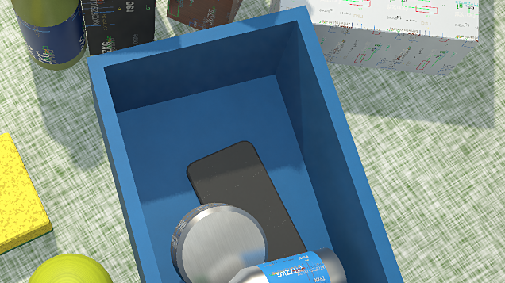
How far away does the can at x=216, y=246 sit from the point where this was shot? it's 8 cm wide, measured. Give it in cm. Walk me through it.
Physical size = 8.0 cm (from the question)
Edge pixels: (175, 268), (256, 219)
Size in the image = √((256 − 175)² + (268 − 219)²) = 95 px
Focal length ≈ 760 px
Distance = focal length × physical size / size in the image = 760 × 8.0 / 95 = 64.0 cm
